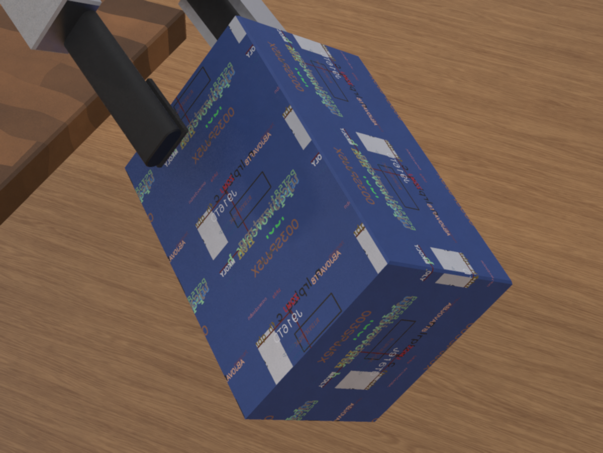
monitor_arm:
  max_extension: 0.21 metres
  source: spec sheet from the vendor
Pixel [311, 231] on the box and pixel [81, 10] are 0.12 metres apart.
